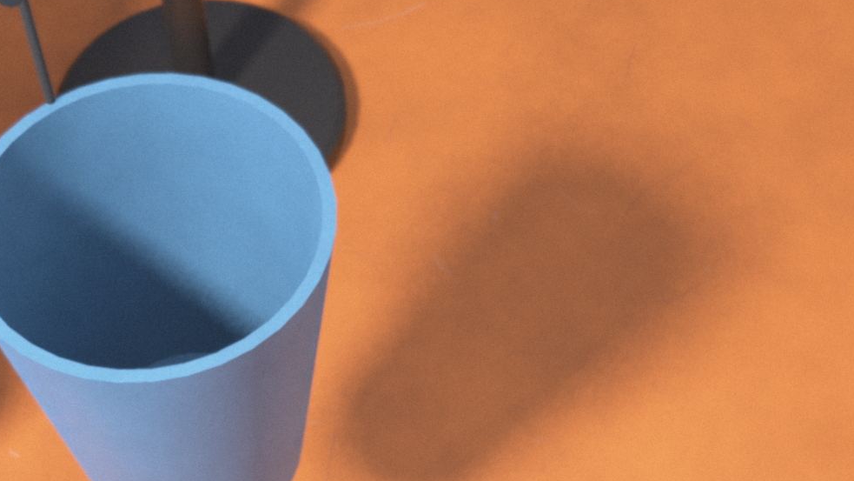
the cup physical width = 78mm.
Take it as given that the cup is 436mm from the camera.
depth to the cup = 436mm.
